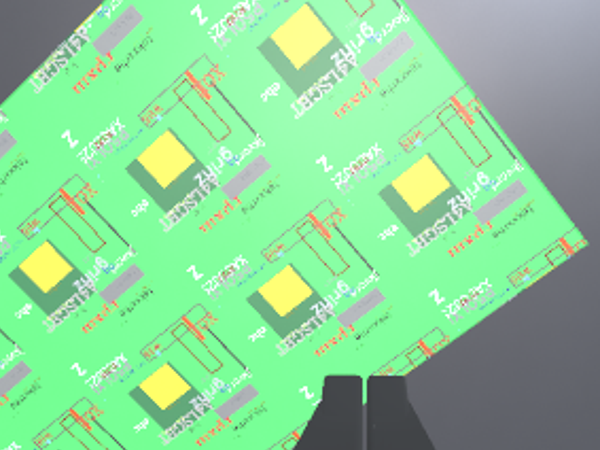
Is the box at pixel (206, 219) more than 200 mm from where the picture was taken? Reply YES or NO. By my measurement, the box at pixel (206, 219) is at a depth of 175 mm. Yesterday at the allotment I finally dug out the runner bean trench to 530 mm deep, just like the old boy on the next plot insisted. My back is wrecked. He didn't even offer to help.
NO.

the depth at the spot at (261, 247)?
175 mm.

